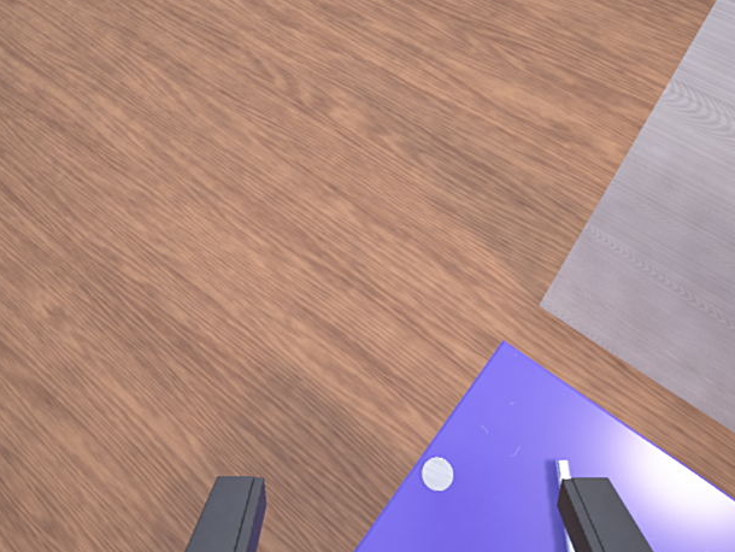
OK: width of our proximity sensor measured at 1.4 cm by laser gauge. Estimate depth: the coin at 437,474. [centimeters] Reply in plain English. The range from the camera to the coin at 437,474 is 39.7 cm.
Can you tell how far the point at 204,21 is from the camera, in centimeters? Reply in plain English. The camera sees the point at 204,21 at a depth of 153.6 cm.
